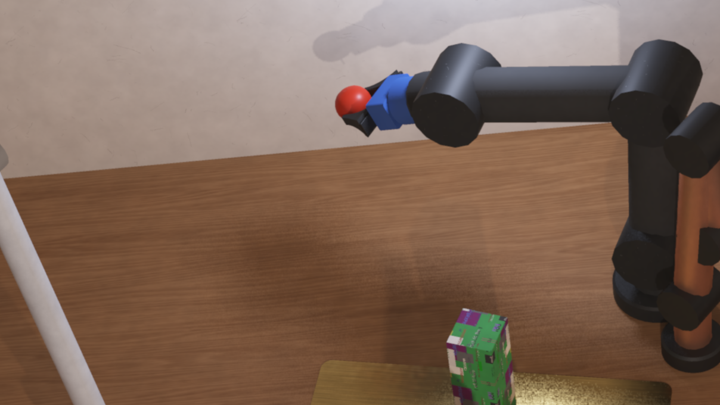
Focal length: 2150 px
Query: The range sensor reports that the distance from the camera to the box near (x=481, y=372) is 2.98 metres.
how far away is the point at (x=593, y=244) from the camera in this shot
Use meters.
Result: 3.33
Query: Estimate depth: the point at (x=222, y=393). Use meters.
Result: 3.19
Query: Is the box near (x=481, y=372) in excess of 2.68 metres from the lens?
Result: Yes.
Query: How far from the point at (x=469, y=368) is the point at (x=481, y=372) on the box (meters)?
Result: 0.02
